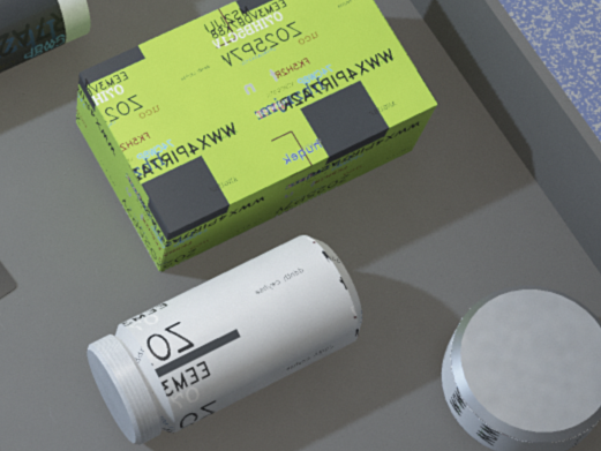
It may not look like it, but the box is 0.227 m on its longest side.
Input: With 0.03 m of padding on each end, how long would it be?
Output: 0.287 m.
